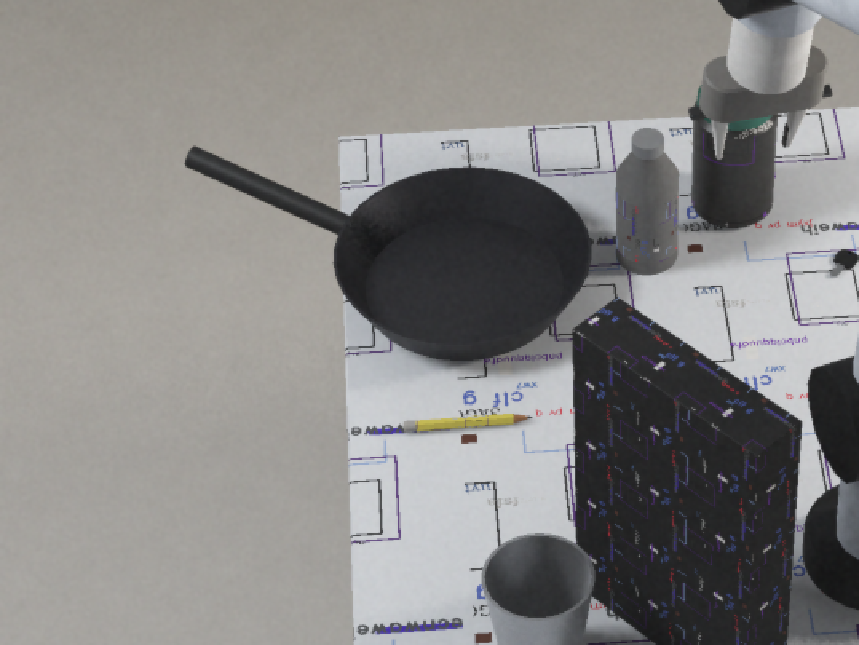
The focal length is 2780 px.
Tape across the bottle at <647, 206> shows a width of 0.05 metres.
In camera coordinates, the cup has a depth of 2.05 metres.
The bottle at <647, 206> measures 0.05 metres across.
